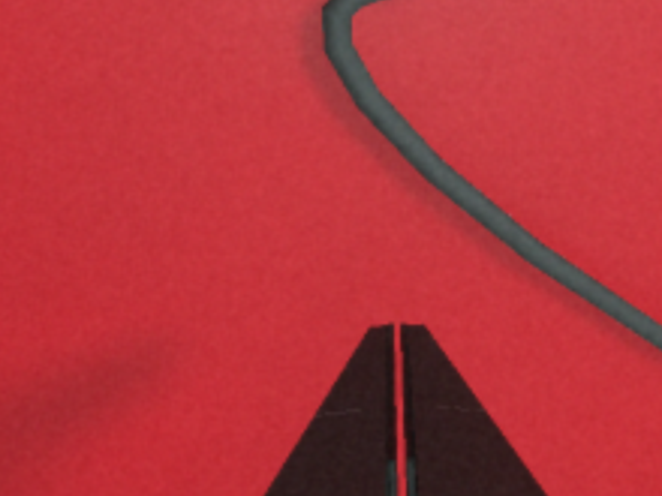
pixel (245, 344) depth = 19.1 centimeters
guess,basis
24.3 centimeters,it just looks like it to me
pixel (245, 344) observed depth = 19.1 centimeters
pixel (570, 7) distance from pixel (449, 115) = 3.6 centimeters
